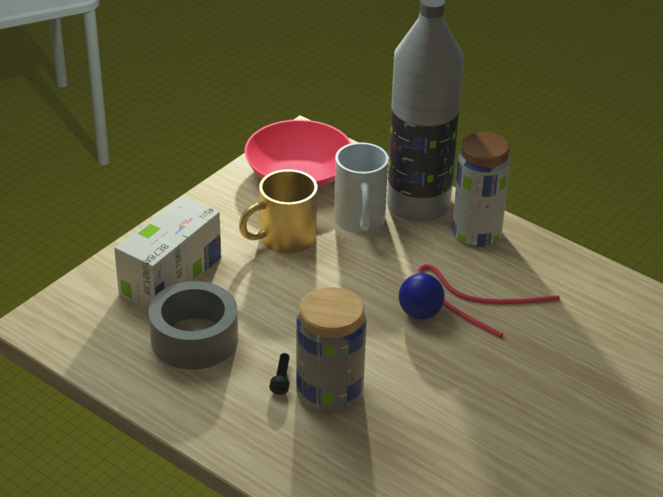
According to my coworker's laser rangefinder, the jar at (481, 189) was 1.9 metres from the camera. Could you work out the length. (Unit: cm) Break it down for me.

Distance = 190.0 cm (from the question)
Edges: (475, 246), (487, 132)
Apparent span = sqrt((487 - 475)**2 + (246 - 132)**2) = 115 px
Focal length ~ 1470 px
Real span = distance * apparent span / focal length = 190.0 * 115 / 1470 = 14.9 cm
